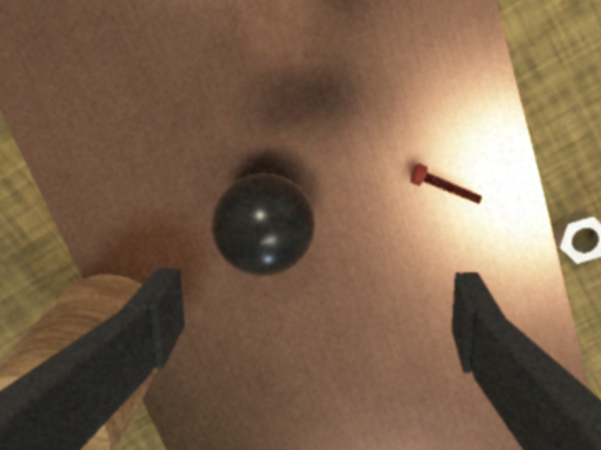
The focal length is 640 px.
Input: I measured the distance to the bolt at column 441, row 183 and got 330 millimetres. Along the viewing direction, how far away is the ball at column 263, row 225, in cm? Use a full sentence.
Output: The camera is 29.9 cm from the ball at column 263, row 225.
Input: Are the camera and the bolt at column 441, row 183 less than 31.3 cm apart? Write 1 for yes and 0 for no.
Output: 0
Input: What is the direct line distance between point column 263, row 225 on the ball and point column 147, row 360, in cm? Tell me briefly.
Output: 12.2 cm
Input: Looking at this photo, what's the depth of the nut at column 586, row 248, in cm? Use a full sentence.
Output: The camera is 34 cm from the nut at column 586, row 248.
